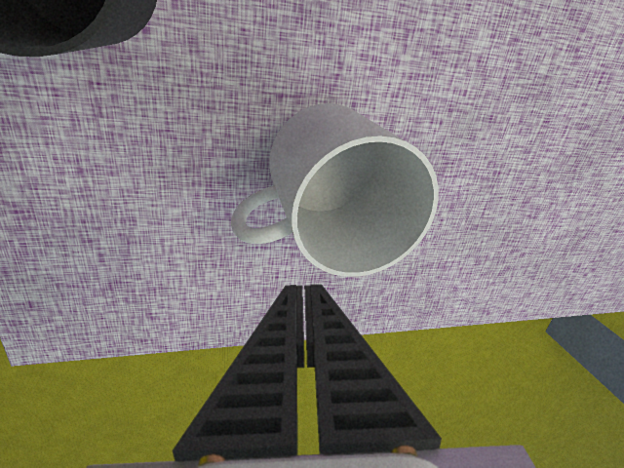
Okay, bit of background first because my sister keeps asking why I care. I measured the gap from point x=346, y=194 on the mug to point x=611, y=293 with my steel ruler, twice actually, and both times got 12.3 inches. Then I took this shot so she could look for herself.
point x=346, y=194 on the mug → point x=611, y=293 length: 12.3 inches
